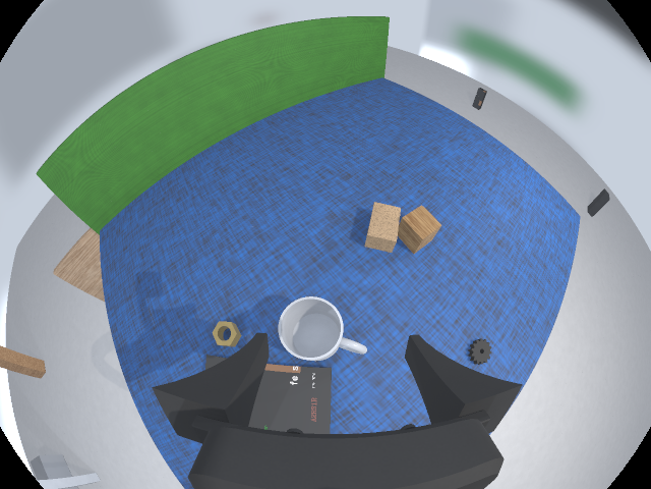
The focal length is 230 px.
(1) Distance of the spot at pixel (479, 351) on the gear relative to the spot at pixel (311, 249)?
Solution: Straight line: 343mm.
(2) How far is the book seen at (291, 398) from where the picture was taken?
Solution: I'd estimate 273mm.
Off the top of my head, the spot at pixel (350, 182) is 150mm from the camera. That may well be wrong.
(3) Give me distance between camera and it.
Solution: 485mm, roughly.
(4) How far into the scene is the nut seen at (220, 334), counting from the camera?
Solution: Maybe 328mm.
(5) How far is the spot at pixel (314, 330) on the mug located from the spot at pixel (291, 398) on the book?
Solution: Somewhere around 111mm.
